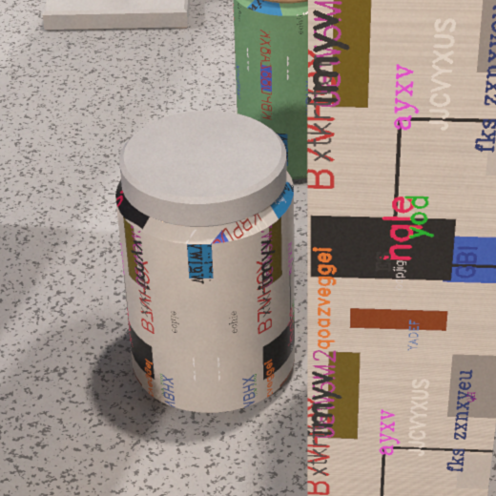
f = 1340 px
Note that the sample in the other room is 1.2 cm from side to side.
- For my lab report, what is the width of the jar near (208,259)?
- 7.4 cm.
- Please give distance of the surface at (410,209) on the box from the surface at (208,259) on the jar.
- 21.1 cm.
